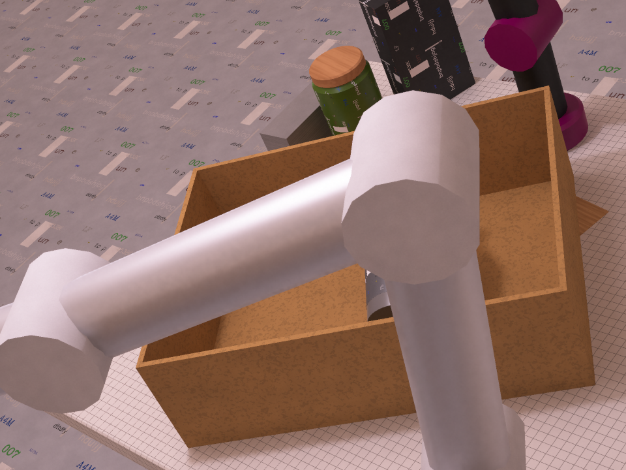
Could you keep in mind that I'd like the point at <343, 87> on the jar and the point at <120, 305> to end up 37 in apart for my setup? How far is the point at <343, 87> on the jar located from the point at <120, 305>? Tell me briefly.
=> Approximately 25.4 in.
